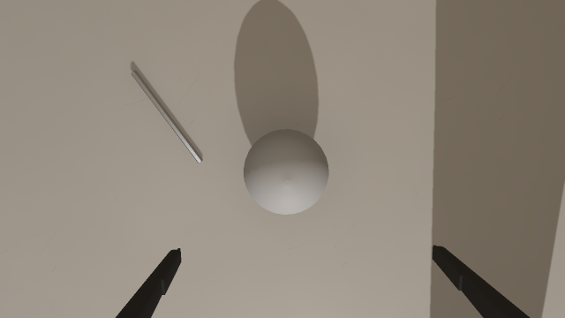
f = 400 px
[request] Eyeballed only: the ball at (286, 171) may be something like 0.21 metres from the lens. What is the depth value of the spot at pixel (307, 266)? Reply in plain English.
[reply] The camera depth at the spot at pixel (307, 266) is 0.31 metres.
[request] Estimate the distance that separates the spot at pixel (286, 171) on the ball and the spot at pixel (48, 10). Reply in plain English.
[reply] From the spot at pixel (286, 171) on the ball to the spot at pixel (48, 10) it is 0.196 metres.
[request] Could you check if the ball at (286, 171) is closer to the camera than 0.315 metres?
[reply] yes
